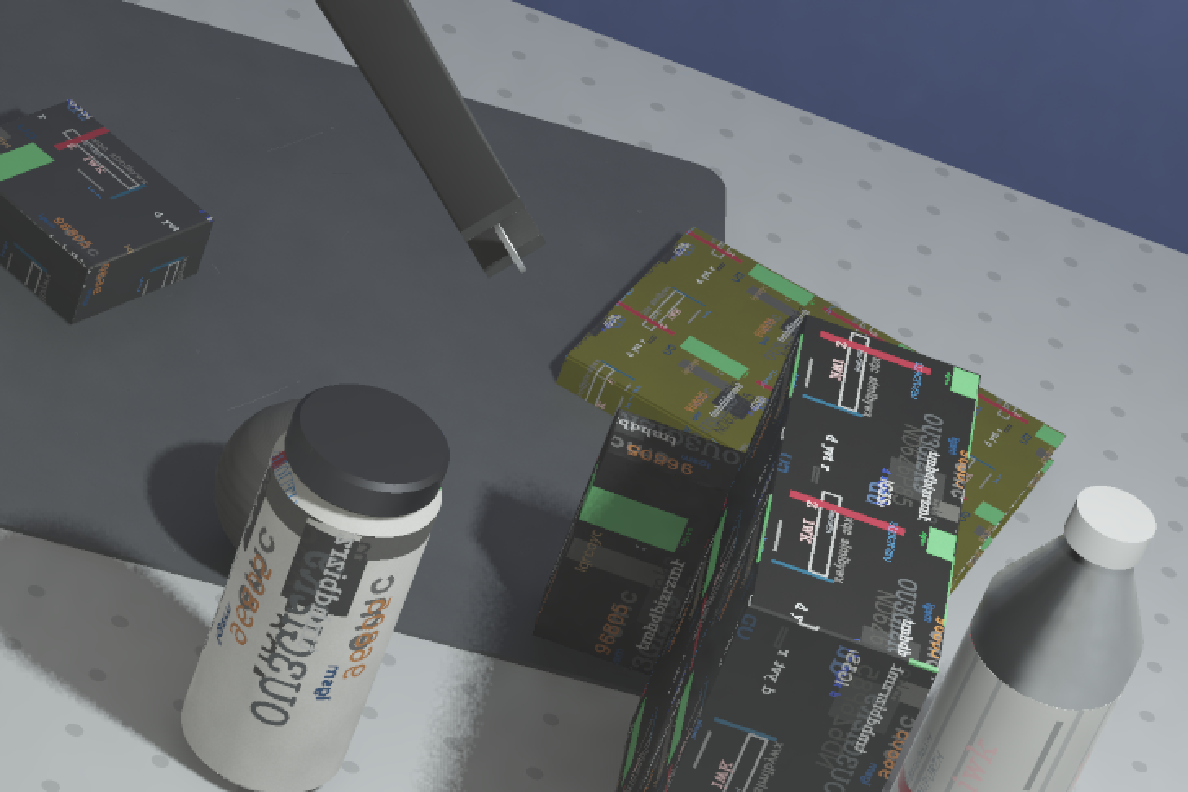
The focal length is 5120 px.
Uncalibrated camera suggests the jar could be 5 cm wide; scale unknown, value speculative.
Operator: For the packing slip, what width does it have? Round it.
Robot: 6 cm
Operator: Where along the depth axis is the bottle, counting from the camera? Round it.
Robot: 183 cm
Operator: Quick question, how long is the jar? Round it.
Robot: 15 cm
